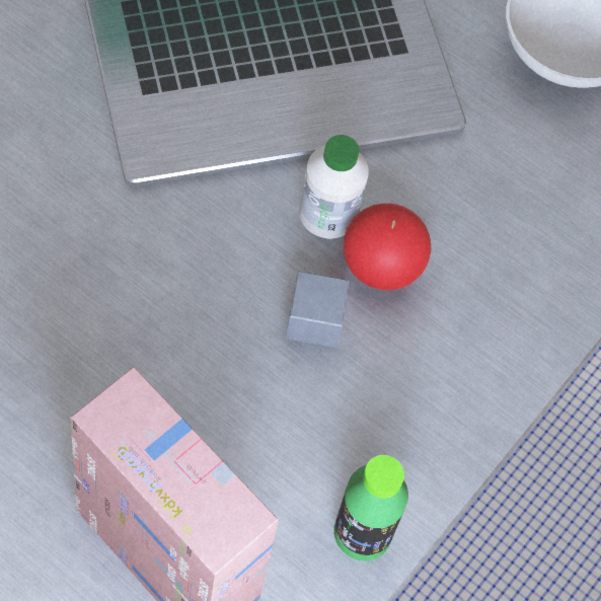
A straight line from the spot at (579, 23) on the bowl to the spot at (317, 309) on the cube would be 44 centimeters long.
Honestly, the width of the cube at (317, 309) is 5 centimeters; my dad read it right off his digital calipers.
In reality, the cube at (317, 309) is 5 centimeters wide.
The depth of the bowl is 186 centimeters.
